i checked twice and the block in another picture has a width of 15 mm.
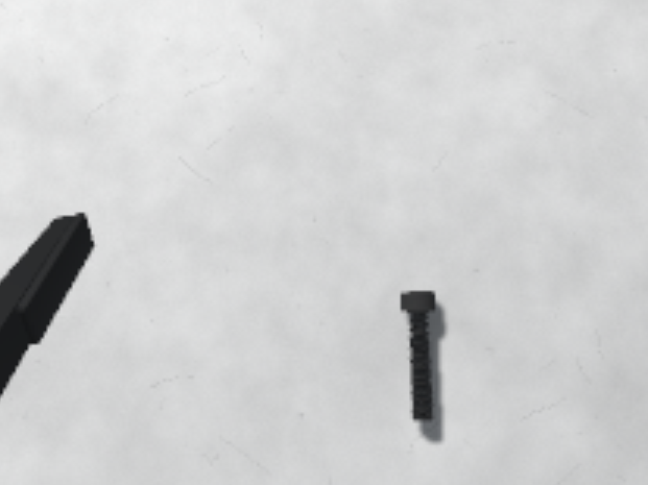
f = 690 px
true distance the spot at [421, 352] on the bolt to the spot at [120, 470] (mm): 143
